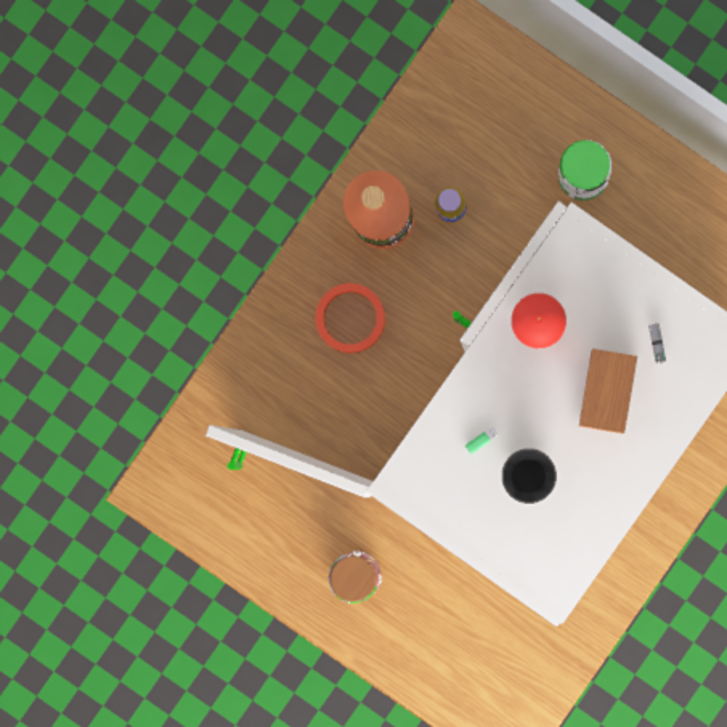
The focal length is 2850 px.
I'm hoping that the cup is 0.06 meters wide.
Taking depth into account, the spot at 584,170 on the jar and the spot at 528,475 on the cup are 0.52 meters apart.
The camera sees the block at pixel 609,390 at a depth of 3.58 meters.
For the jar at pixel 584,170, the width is 0.07 meters.
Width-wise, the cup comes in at 0.07 meters.
